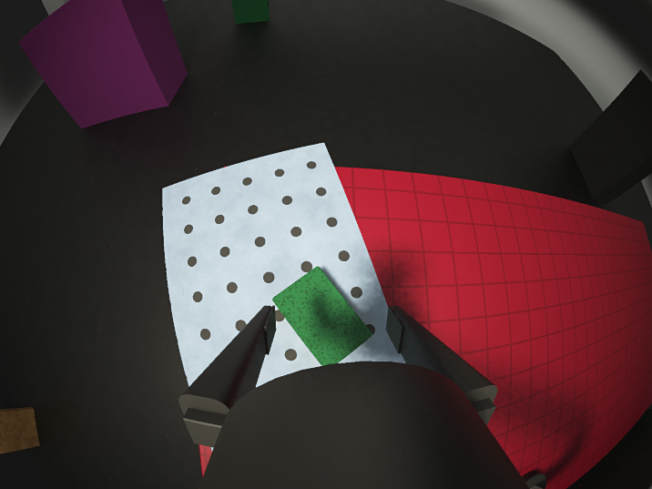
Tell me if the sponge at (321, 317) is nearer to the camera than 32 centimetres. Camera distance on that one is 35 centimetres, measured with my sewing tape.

no

